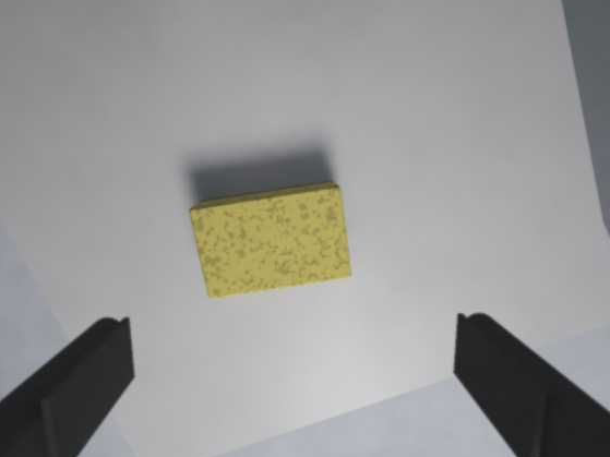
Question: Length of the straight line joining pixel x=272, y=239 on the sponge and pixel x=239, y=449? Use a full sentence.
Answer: In the real scene, pixel x=272, y=239 on the sponge and pixel x=239, y=449 are separated by 214 mm, point to point.

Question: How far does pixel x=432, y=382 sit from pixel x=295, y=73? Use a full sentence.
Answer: Measured in 3D, the distance from pixel x=295, y=73 to pixel x=432, y=382 is 284 mm.

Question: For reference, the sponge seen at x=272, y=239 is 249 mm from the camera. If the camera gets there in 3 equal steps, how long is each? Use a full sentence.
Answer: It works out to 83 mm.

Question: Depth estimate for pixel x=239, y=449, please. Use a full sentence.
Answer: Pixel x=239, y=449 sits 328 mm from the camera.

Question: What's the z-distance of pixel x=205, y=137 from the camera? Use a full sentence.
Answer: Pixel x=205, y=137 has a depth from the camera of 259 mm.

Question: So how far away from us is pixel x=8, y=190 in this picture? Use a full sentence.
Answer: In camera coordinates, pixel x=8, y=190 has a depth of 261 mm.

